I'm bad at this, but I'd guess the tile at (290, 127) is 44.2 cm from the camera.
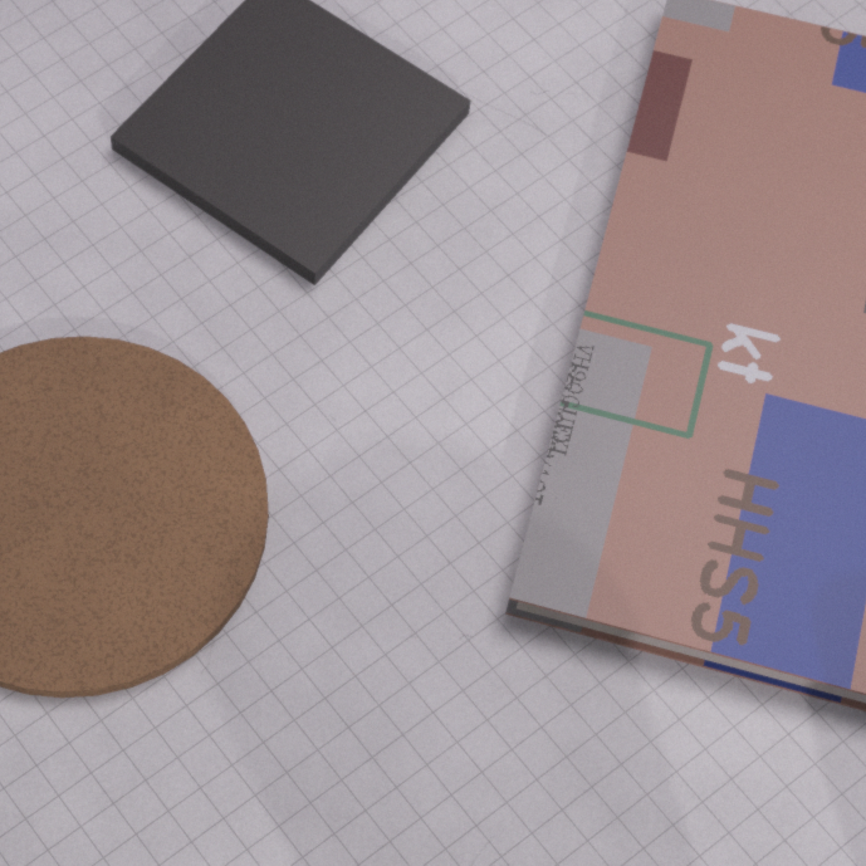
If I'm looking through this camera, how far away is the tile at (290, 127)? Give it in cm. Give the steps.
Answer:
True size ≈ 6.3 cm
Edge pixels: (190, 57), (395, 195)
Size in the image = √((395 - 190)² + (195 - 57)²) = 247 px
Focal length ≈ 2110 px
Distance from the camera = focal length × true size / size in the image = 2110 × 6.3 / 247 = 53.8 cm
